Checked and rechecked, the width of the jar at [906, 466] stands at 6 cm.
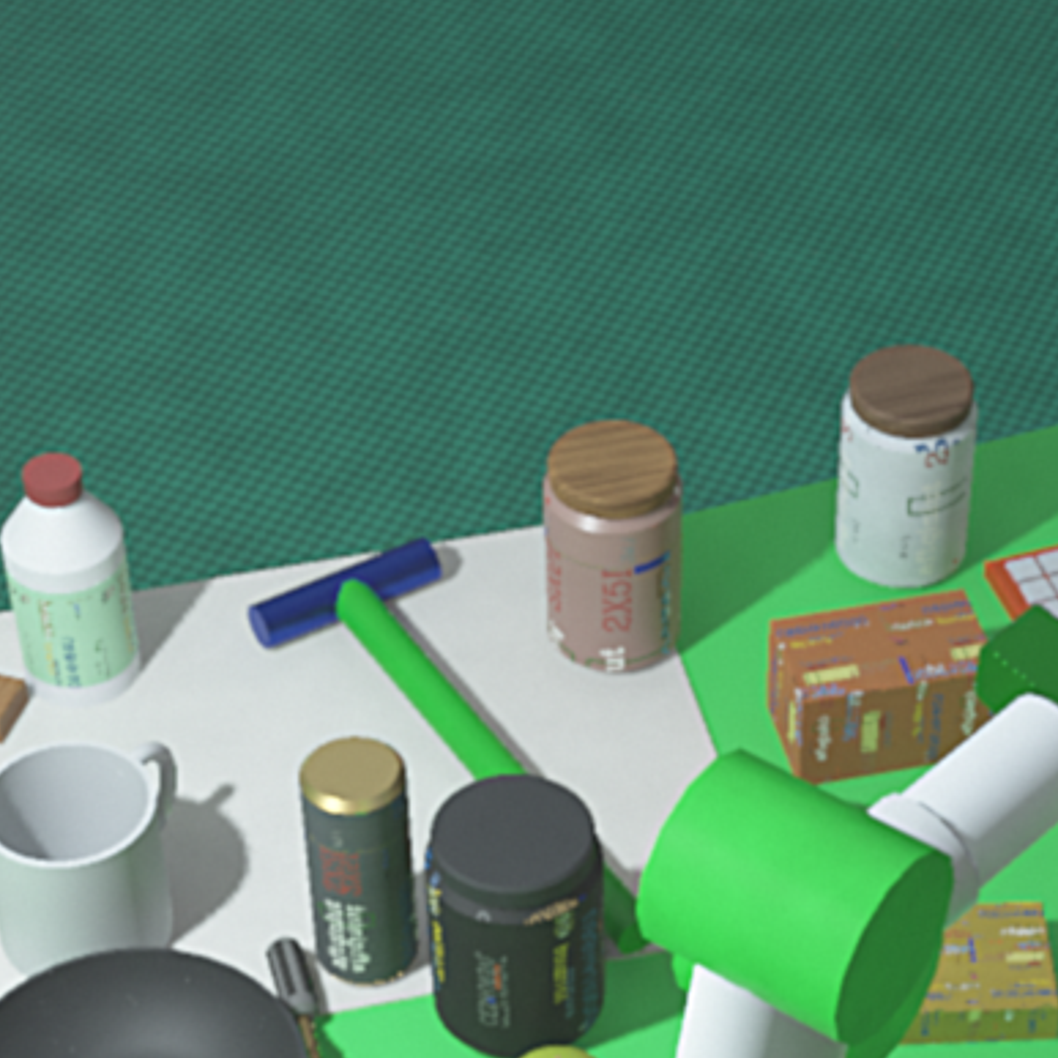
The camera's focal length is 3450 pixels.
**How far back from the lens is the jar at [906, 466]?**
It's 156 cm away.

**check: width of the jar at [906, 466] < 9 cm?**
Yes.

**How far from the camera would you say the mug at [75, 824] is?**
The camera is 146 cm from the mug at [75, 824].

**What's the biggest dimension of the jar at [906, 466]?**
11 cm end to end.

